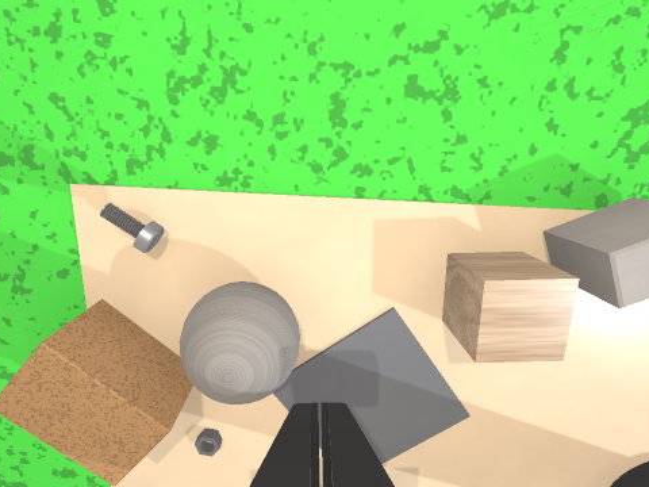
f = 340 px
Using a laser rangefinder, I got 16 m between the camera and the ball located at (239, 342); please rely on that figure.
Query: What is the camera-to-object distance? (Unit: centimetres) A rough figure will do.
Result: That 16 m doesn't fit this picture. I'd estimate 16 centimeters.
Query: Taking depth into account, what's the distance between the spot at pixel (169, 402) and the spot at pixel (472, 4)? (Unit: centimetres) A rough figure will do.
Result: 28 centimeters
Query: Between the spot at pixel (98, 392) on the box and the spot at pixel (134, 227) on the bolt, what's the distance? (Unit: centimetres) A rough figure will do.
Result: 9 centimeters
